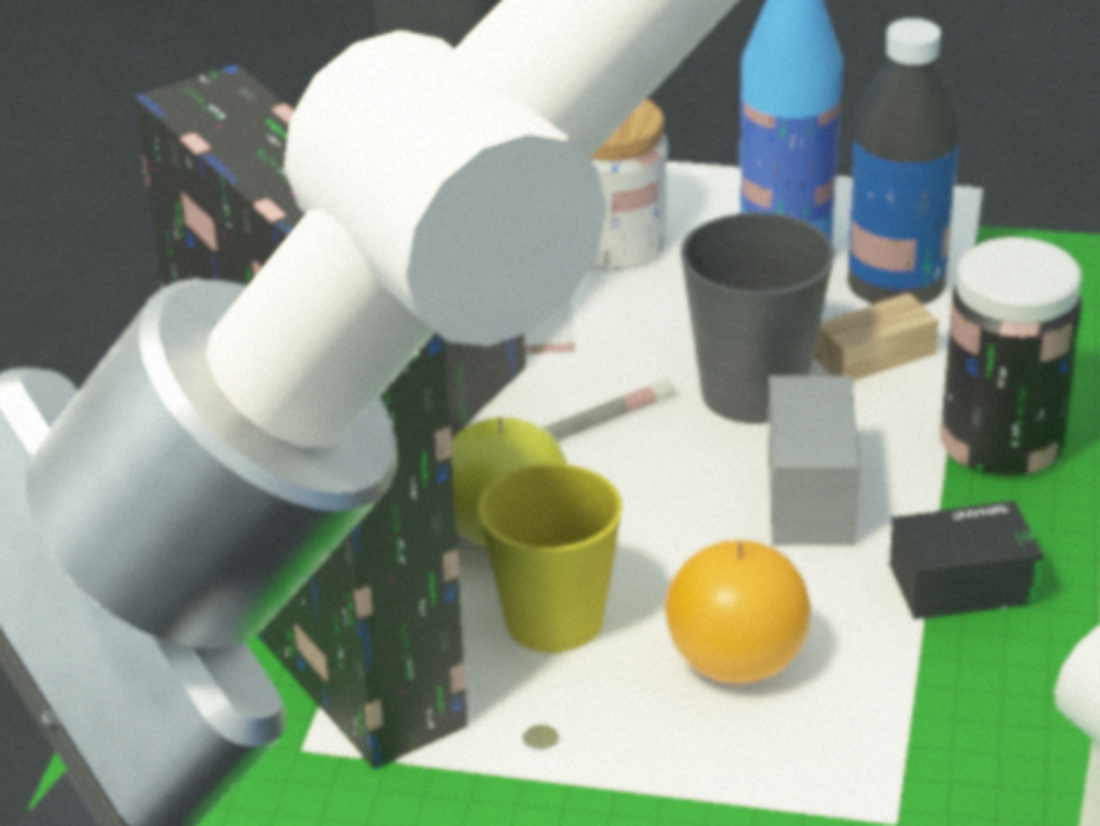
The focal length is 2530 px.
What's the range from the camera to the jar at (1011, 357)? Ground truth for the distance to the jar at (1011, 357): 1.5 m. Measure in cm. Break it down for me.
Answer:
Depth = 150.0 cm (your figure)
No estimate is needed, so the answer is 150.0 cm.
